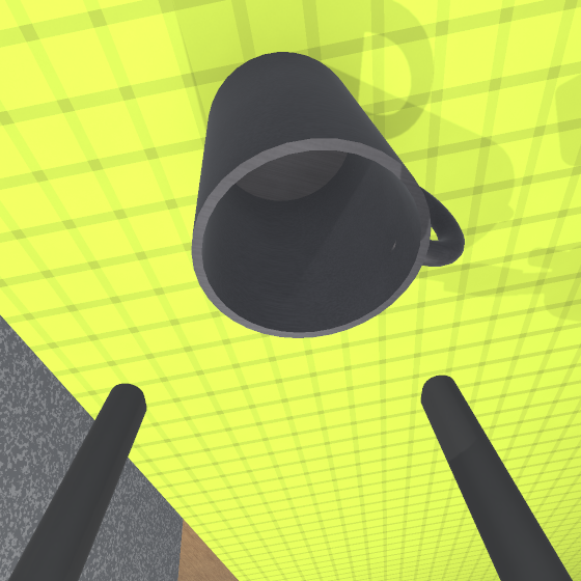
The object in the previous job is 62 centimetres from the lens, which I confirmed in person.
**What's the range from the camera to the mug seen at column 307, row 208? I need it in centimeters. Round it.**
21 centimetres

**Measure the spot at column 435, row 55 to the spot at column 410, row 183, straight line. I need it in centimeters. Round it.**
11 centimetres

